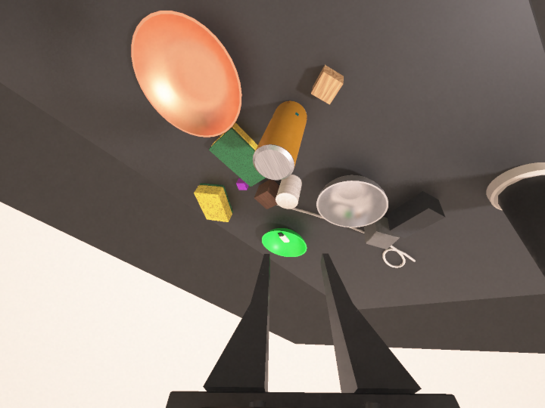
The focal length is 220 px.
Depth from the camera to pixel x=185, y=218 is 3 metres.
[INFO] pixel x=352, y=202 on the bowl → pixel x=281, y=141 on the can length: 0.33 metres
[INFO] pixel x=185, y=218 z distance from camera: 3 metres
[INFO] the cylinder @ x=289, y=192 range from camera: 0.51 metres
